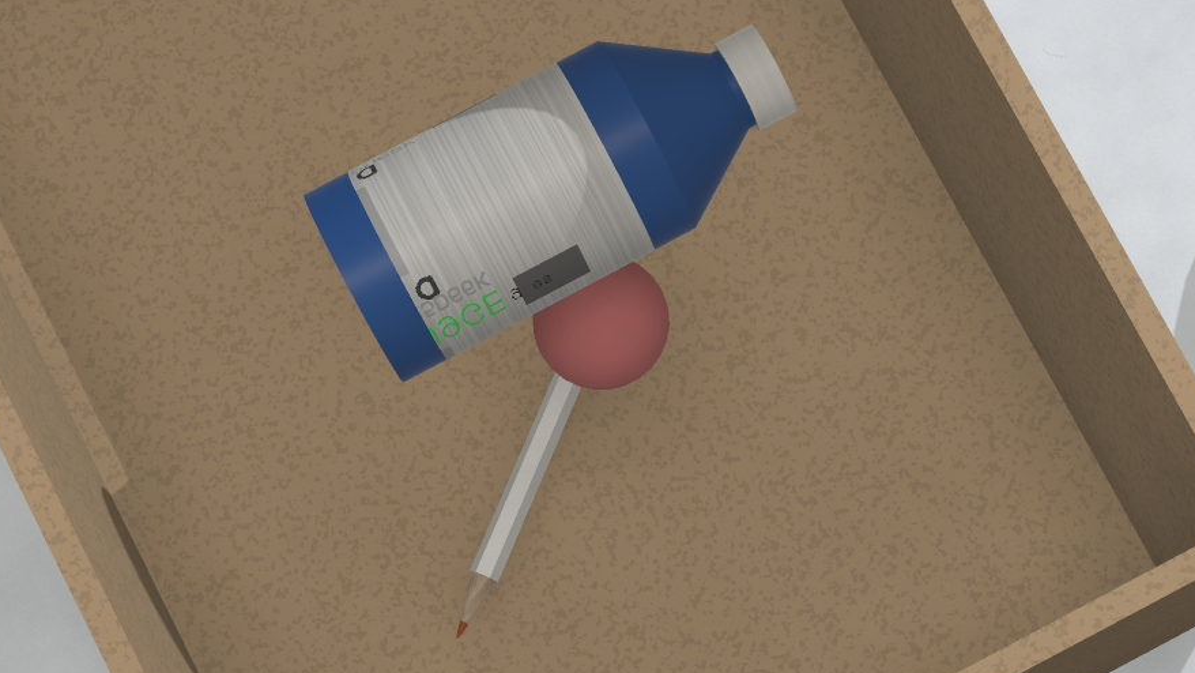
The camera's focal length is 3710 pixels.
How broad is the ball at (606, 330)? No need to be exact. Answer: Approx. 4 centimeters
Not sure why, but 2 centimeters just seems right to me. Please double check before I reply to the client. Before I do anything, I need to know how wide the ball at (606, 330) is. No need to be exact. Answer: Approx. 4 centimeters
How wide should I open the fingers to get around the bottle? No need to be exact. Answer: Approx. 6 centimeters
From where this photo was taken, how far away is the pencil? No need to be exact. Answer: Approx. 118 centimeters
